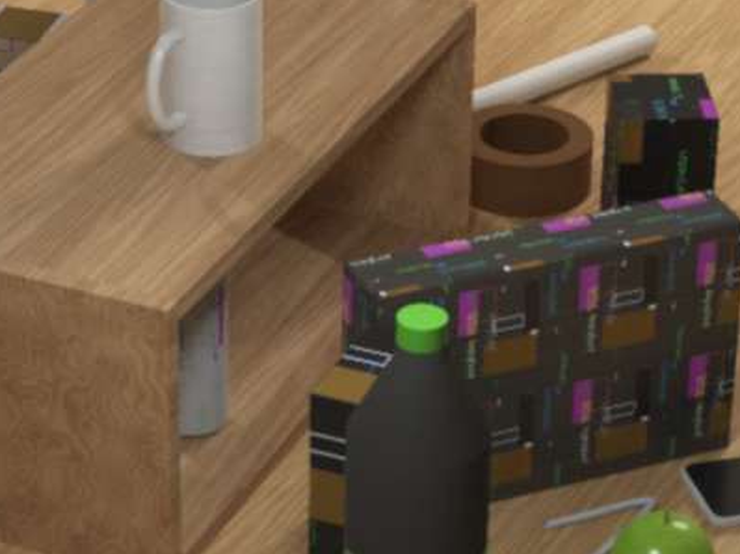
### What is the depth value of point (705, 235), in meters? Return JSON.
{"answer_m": 2.3}

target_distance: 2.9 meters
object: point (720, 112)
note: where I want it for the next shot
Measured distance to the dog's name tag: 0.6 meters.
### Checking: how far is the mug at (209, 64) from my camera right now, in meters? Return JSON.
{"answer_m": 2.2}

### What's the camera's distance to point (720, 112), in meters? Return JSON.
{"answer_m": 2.8}

